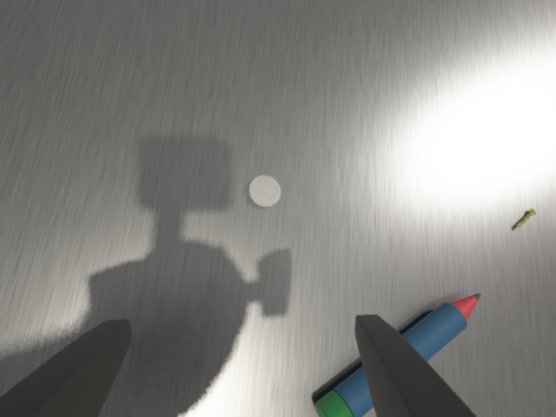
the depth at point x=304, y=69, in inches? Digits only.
9.4

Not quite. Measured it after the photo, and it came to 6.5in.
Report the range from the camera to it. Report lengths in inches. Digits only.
6.5

